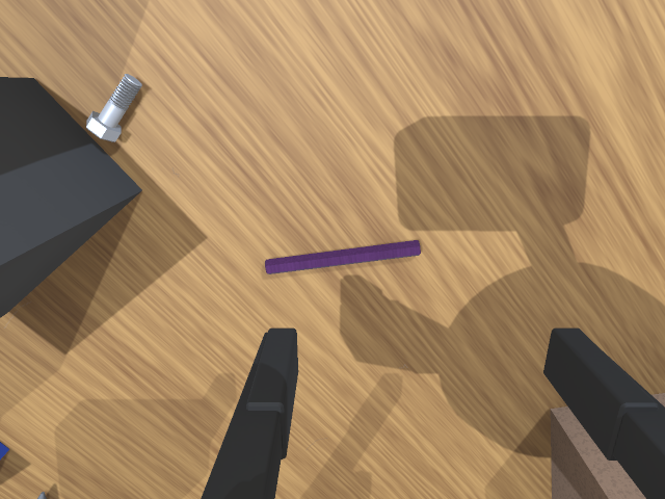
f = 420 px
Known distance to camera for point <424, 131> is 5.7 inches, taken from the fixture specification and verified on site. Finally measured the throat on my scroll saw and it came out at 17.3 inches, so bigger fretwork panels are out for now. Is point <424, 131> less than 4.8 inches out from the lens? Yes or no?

no

